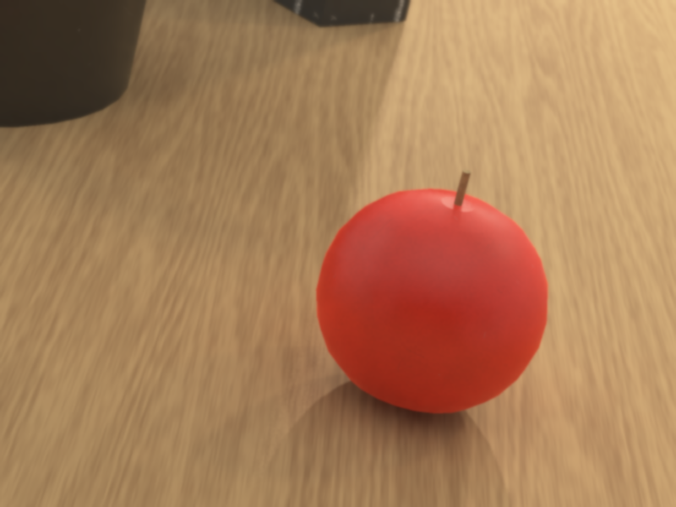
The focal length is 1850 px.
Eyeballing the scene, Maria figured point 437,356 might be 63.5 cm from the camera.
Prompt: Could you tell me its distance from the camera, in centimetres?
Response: 50.5

